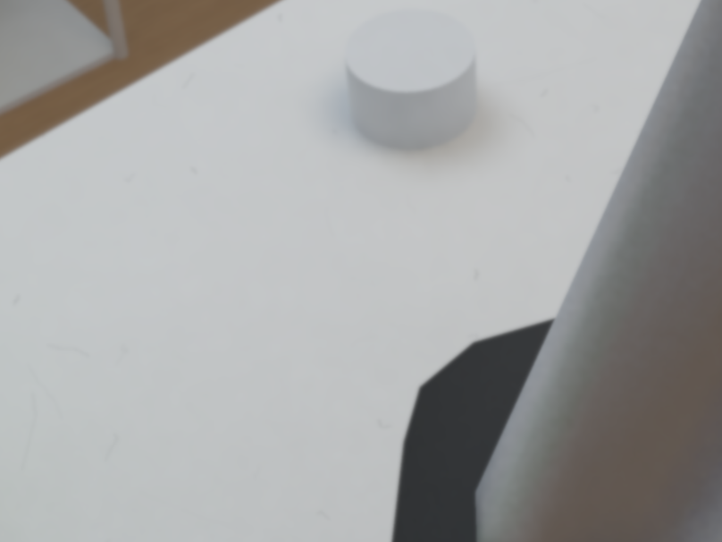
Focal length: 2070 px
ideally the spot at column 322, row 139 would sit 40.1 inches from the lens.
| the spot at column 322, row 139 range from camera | 30.5 inches |
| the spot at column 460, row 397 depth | 19 inches |
